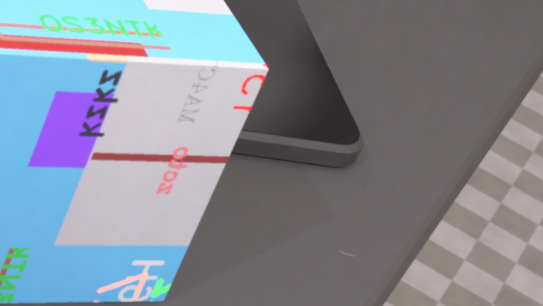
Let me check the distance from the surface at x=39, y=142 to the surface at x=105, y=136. 16 millimeters.
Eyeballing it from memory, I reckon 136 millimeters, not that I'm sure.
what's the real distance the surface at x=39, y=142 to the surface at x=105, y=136 16 millimeters.
